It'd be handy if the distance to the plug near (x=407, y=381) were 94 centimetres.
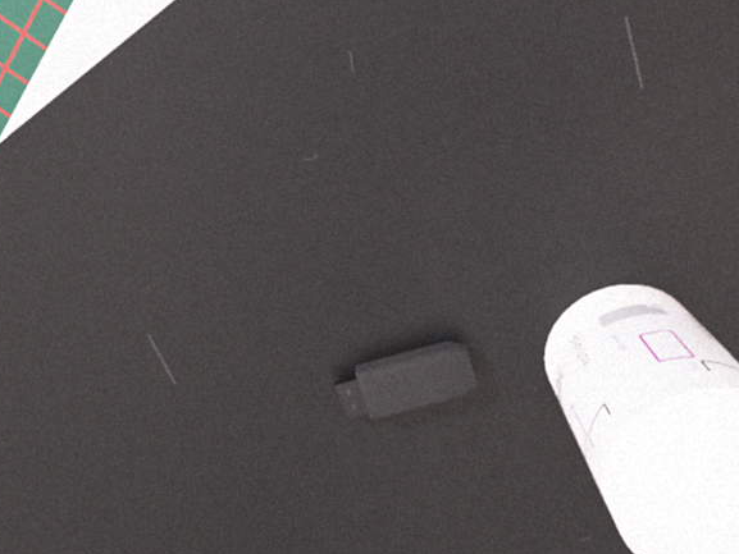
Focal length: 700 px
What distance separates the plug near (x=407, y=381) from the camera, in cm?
~23.9 centimeters
